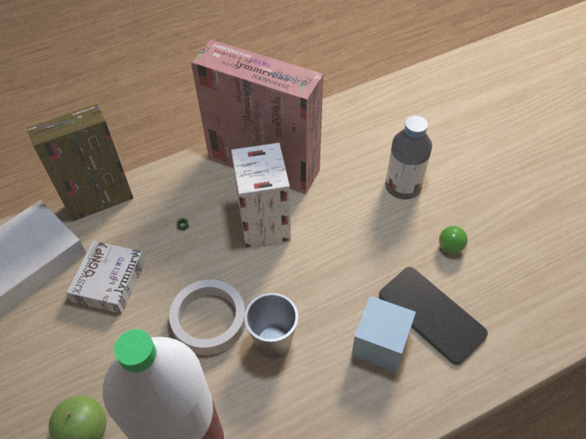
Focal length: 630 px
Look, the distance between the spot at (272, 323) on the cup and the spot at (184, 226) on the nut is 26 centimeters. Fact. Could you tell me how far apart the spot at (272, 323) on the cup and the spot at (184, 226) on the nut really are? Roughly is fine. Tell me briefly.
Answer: 26 centimeters, going by the figure you gave.
